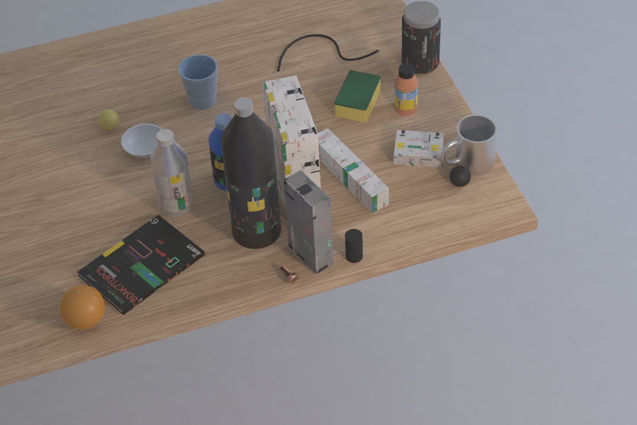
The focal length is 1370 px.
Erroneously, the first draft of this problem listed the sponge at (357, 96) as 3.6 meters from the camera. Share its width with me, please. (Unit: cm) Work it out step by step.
Depth ≈ 263.5 cm
Edge pixels: (341, 88), (374, 103)
Size in pixels = √((374 − 341)² + (103 − 88)²) = 36 px
Physical size = depth × size in pixels ÷ focal length = 263.5 × 36 ÷ 1370 = 6.9 cm
